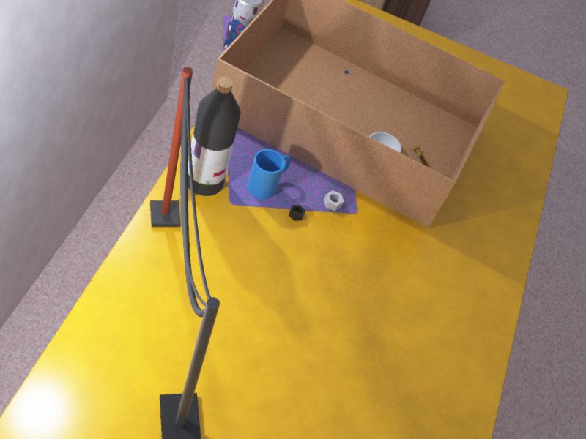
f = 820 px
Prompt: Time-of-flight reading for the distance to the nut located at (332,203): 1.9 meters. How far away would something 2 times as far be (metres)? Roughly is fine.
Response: That would be 3.8 meters.

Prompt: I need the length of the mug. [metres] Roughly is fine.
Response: It's 0.1 meters long.

